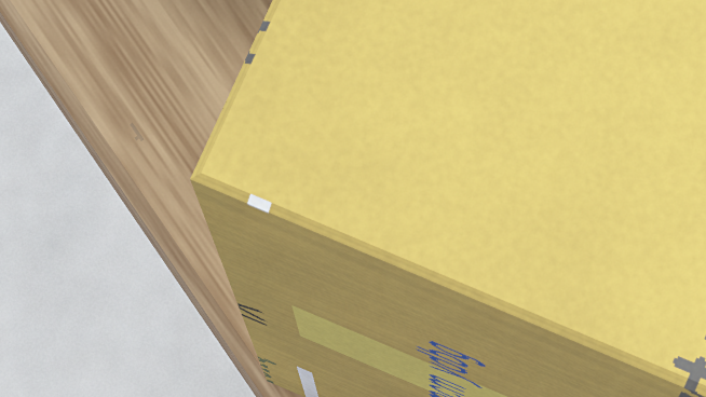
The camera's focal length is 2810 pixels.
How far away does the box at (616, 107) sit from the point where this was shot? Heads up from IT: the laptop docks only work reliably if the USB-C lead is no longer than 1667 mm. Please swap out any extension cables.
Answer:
260 mm.
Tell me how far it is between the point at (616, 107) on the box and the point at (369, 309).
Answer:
41 mm.
